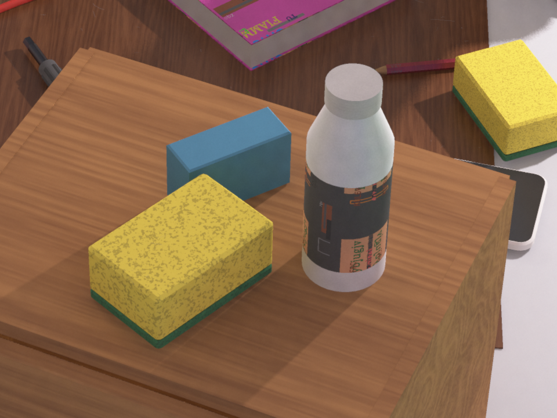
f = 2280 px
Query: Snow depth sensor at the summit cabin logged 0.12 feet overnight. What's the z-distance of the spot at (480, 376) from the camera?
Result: 4.6 feet
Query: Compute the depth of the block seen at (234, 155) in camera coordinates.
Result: 4.2 feet
